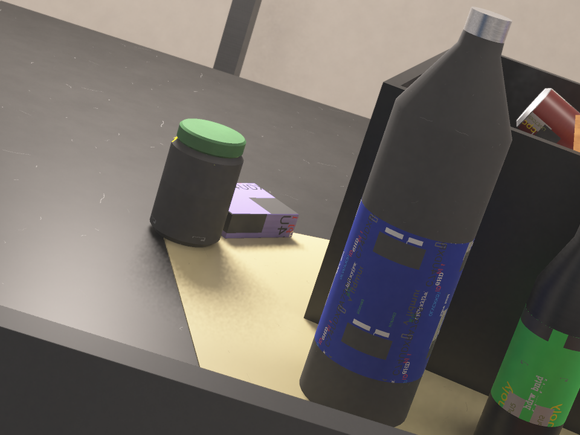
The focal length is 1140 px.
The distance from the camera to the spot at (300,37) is 406.1 cm.
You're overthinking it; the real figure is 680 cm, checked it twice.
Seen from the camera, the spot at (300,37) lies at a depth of 680 cm.
